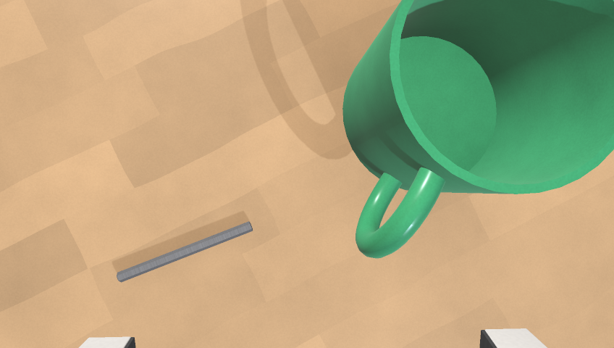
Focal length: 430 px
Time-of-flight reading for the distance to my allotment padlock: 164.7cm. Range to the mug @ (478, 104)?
Somewhere near 22.6cm.
